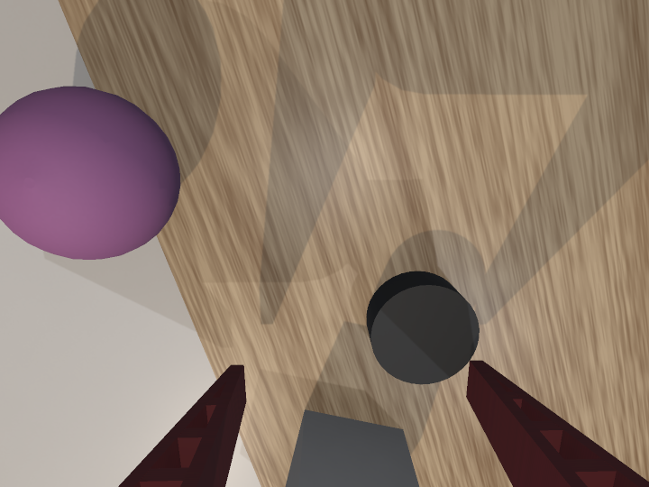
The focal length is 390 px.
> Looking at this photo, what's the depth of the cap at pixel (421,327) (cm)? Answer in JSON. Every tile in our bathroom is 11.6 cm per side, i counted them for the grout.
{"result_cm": 10.9}
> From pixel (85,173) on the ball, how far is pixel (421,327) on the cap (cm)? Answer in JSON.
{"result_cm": 8.9}
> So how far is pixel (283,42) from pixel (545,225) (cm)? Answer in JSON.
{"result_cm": 9.2}
